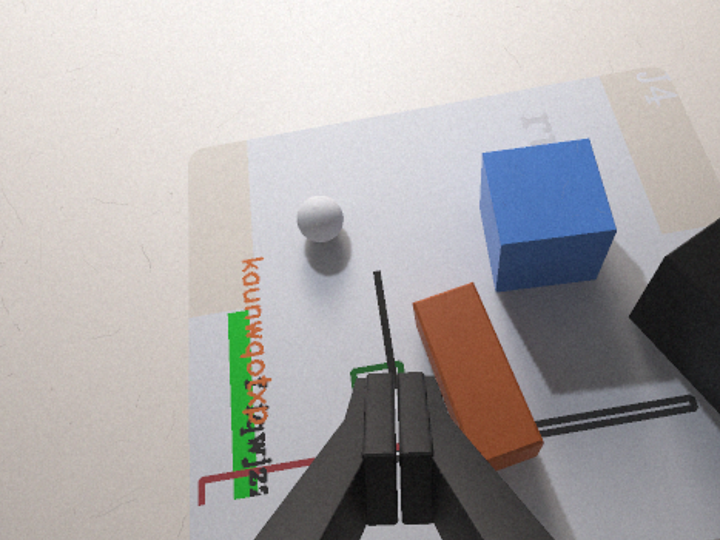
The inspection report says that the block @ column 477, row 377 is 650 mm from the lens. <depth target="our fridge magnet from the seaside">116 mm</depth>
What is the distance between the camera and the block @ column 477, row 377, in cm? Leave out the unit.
65
